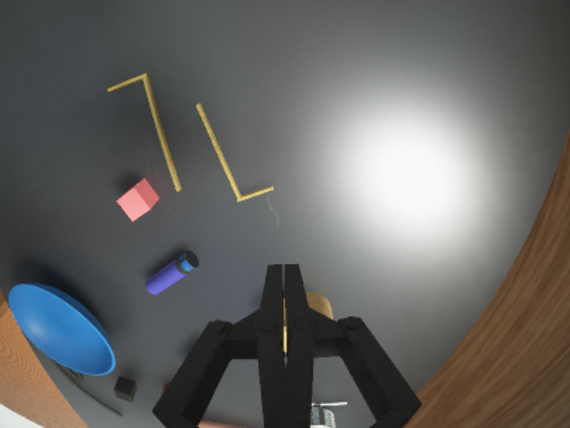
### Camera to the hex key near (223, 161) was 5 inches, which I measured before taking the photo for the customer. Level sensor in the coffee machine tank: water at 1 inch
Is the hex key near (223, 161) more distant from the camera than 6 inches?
No

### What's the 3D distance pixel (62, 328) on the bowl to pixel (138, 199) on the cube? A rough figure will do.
About 6 inches

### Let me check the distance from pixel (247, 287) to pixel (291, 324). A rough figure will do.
About 4 inches

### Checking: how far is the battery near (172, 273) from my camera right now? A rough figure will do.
About 6 inches

